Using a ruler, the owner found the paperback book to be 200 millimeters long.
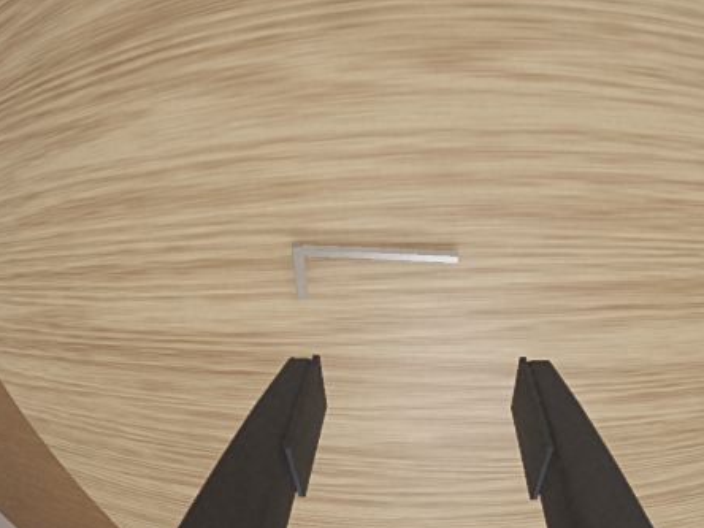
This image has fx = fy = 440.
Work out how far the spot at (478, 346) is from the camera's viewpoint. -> 196 millimeters
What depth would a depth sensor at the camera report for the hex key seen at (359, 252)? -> 178 millimeters
